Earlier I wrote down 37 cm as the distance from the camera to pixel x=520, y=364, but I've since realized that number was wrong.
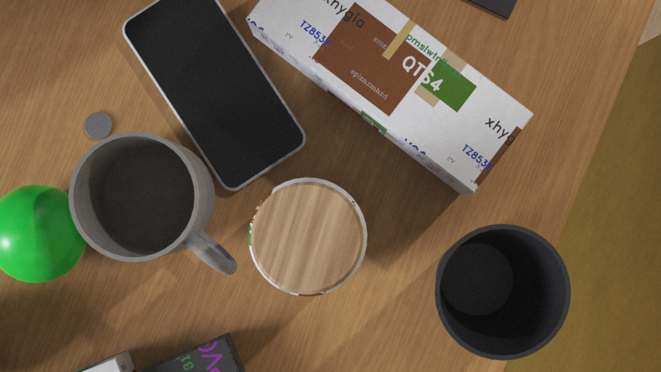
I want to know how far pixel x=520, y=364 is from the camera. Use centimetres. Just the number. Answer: 146.8
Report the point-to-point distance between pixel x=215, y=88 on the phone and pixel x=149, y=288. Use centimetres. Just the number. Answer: 14.9
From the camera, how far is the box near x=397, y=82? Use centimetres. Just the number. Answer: 65
